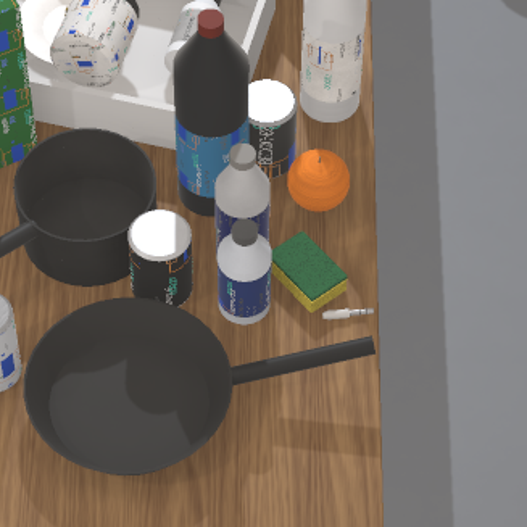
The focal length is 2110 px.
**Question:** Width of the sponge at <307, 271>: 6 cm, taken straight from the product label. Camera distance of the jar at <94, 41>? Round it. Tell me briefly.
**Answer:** The camera is 252 cm from the jar at <94, 41>.

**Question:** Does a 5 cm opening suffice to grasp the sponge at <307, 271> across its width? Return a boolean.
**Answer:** false

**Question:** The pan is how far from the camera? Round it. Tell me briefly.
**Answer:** The depth is 241 cm.

